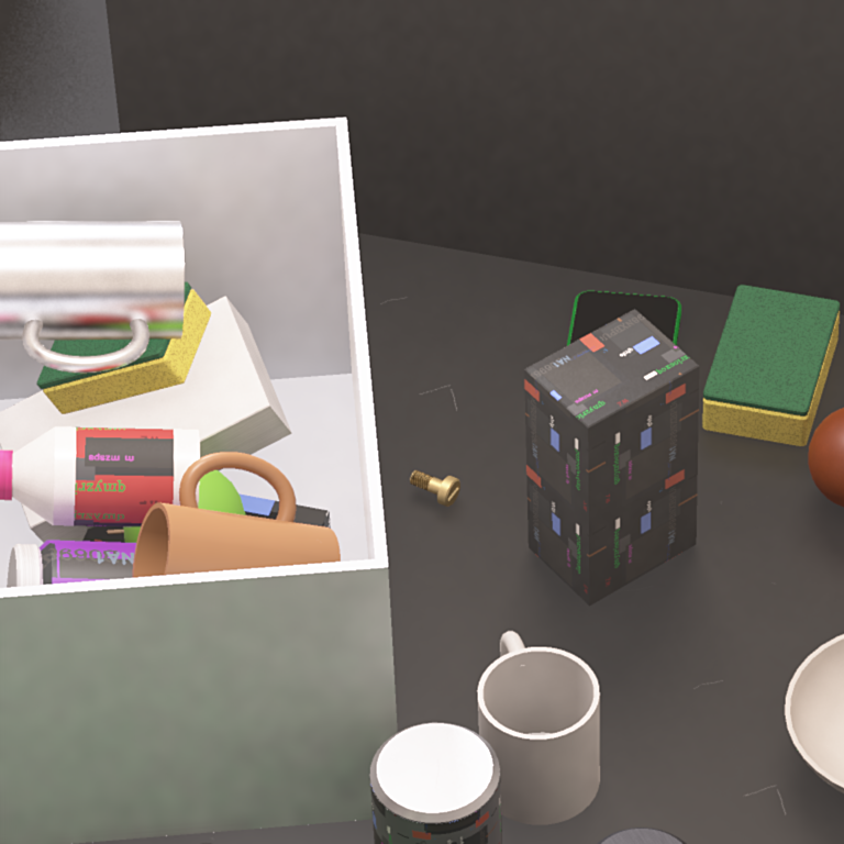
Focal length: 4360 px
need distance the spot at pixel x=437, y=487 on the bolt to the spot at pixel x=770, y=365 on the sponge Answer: 0.23 metres
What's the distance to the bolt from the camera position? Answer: 2.77 metres
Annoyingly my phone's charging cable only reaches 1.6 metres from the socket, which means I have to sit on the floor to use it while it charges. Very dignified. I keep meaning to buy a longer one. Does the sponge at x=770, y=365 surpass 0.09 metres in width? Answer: No
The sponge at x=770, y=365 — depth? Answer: 2.81 metres
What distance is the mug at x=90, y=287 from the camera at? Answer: 2.62 metres
